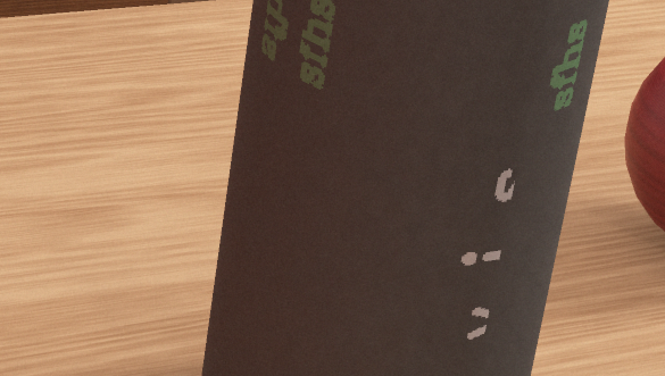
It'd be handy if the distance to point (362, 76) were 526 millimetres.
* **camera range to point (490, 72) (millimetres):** 427
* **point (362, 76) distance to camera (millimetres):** 428
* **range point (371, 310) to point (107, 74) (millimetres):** 210
